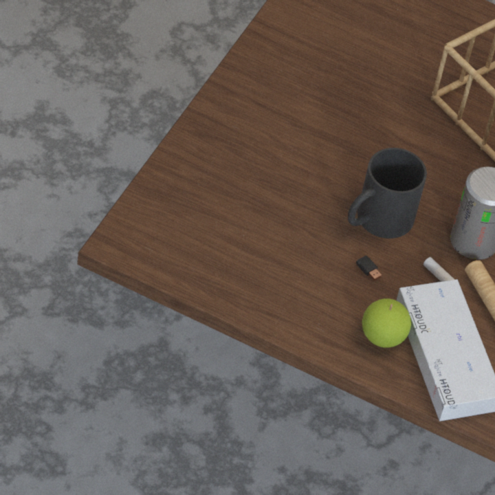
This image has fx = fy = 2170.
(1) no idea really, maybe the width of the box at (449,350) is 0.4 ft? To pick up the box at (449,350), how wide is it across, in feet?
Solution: 0.3 ft
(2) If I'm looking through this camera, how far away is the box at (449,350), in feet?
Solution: 9 ft
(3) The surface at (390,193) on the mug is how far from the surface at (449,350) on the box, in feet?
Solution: 0.7 ft
